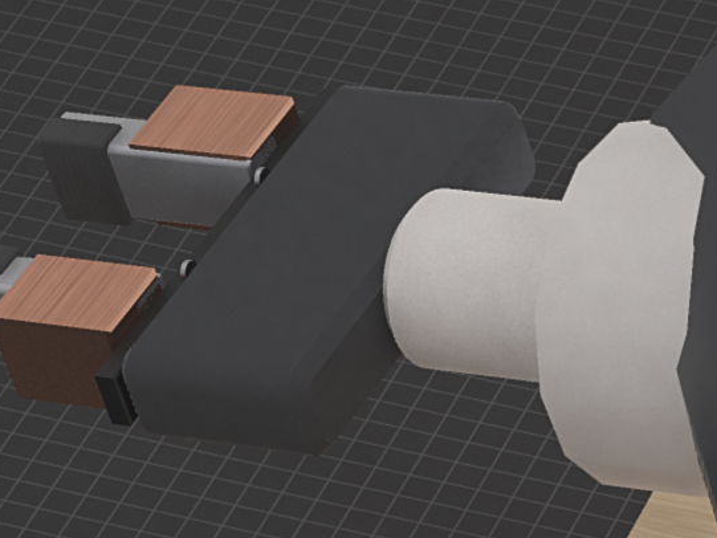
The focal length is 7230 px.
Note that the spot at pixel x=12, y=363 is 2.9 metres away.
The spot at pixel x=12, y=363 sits 2.9 metres from the camera.
